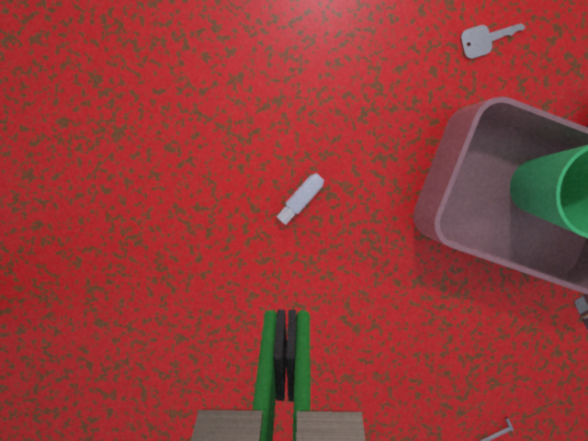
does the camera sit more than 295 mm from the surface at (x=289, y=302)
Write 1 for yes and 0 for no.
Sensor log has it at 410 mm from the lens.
1

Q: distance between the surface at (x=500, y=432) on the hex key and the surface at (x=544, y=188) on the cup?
roughly 285 mm

